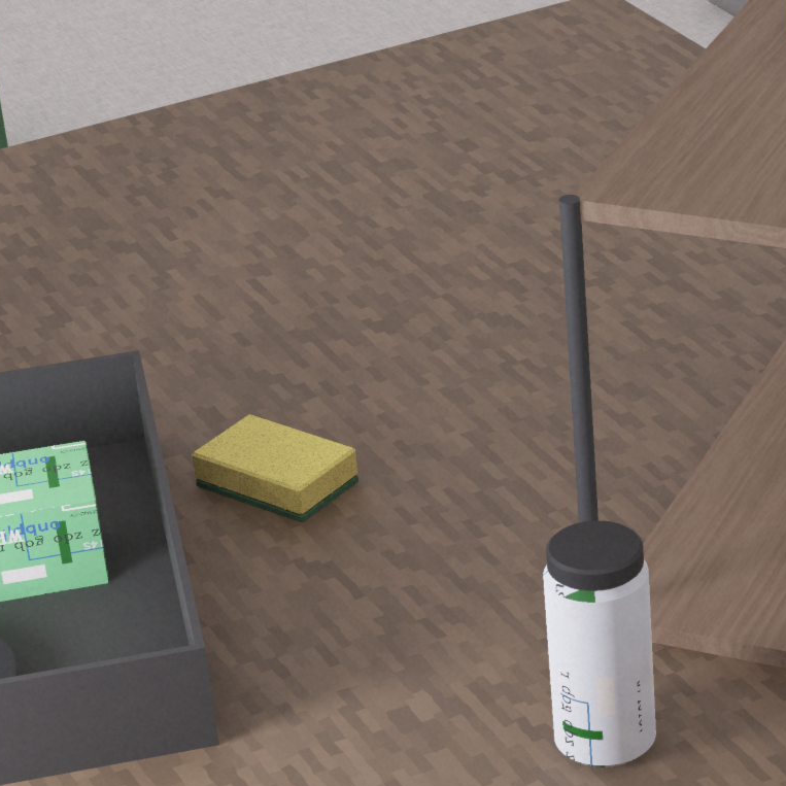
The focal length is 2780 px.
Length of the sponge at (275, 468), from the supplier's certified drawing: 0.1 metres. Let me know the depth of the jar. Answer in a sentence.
The distance between the lens and the jar is 1.5 metres.
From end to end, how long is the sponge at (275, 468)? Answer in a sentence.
The true length of the sponge at (275, 468), not its pixel size, is 0.1 metres.
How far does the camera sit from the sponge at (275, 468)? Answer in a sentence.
The depth of the sponge at (275, 468) is 1.8 metres.
